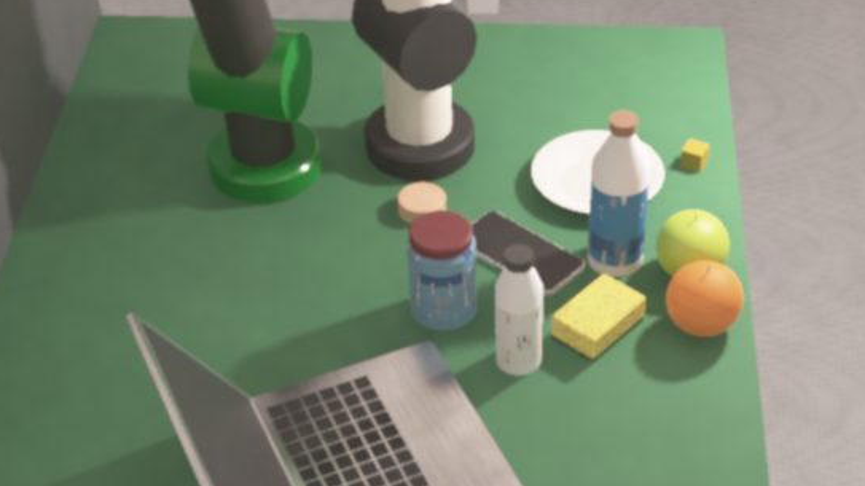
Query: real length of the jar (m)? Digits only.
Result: 0.13
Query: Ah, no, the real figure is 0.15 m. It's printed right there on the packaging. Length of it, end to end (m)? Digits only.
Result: 0.15
